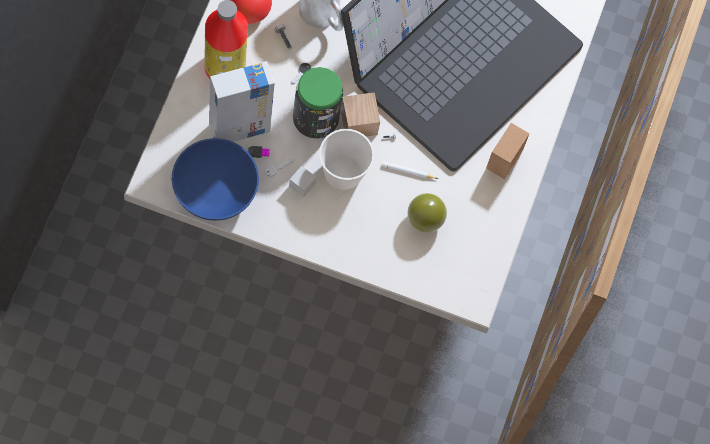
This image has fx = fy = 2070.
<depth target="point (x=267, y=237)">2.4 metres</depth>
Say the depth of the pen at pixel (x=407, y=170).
about 2.44 metres

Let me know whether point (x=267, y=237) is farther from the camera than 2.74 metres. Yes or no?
no

